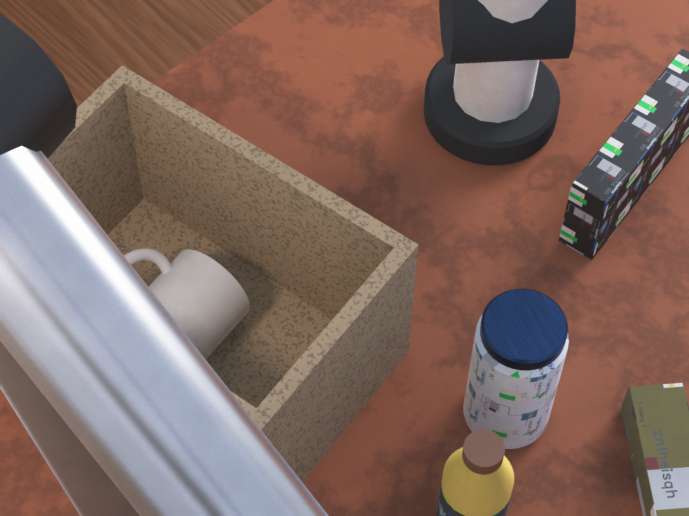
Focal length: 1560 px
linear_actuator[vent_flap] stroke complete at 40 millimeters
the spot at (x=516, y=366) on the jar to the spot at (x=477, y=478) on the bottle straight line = 97 millimeters.
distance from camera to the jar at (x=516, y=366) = 1180 millimeters.
